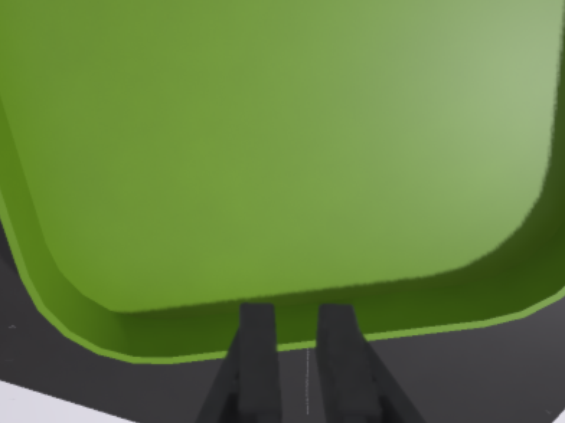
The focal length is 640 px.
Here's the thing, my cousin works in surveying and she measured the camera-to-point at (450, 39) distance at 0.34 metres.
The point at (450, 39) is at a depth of 0.34 metres.
